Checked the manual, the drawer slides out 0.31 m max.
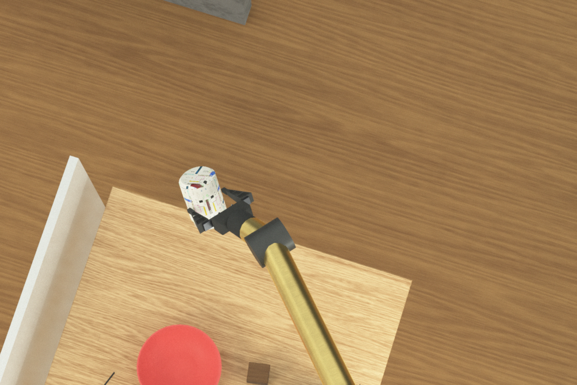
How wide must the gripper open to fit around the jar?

0.08 m.

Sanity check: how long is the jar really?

0.11 m.

